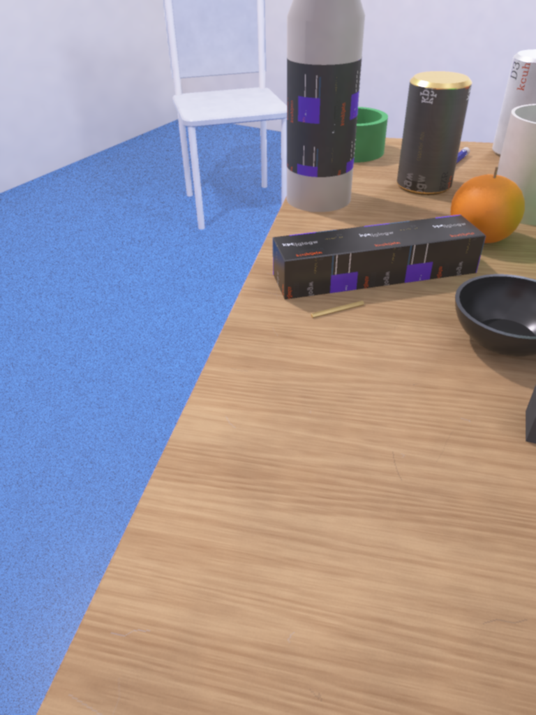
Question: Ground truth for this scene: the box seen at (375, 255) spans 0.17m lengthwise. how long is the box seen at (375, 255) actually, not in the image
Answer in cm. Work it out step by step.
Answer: Real size: about 17.0 cm (as stated)
So the length is 17.0 cm.
